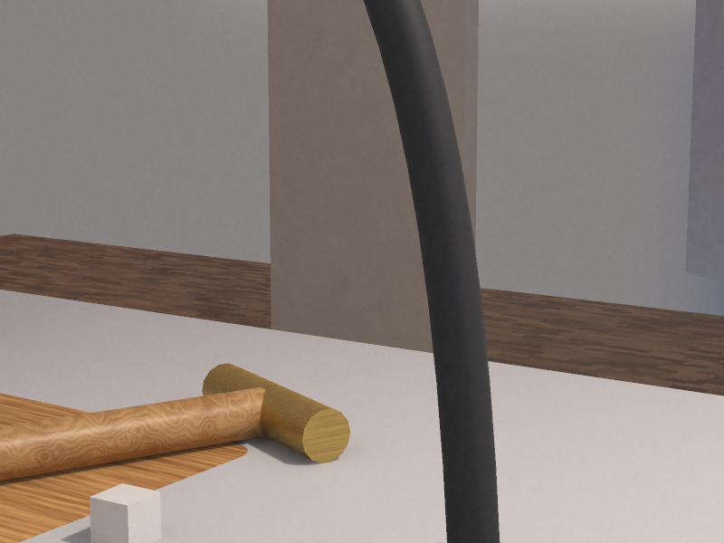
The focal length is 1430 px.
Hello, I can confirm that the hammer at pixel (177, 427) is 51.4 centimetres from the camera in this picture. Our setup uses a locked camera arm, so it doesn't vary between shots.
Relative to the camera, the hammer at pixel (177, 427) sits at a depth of 51.4 centimetres.
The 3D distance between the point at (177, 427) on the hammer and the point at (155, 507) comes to 8.3 centimetres.
